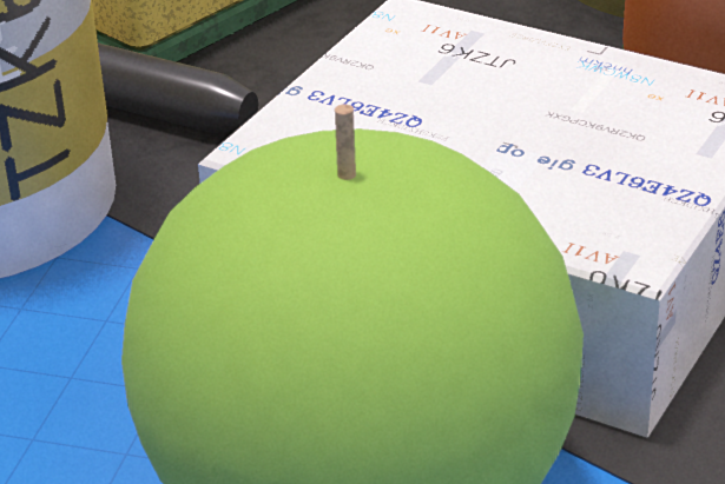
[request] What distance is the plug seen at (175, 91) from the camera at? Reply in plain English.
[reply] The plug seen at (175, 91) has a depth from the camera of 35.4 cm.
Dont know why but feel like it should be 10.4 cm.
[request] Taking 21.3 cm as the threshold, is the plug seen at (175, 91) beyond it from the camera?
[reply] yes
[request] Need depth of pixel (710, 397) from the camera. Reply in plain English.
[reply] The distance between the lens and pixel (710, 397) is 28.8 cm.
